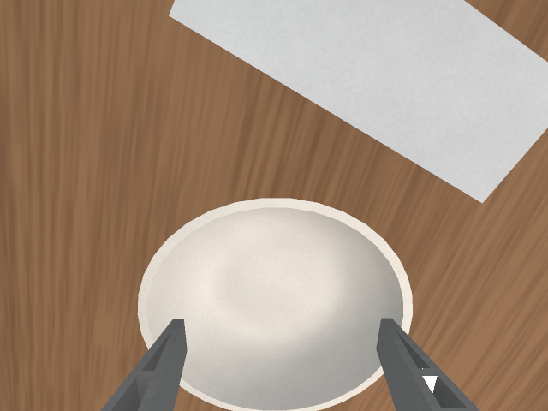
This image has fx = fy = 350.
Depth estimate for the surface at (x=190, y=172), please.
121 mm
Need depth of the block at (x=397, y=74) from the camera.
78 mm
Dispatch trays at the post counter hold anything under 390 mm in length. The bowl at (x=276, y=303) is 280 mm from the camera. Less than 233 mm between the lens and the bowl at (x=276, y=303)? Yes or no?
no
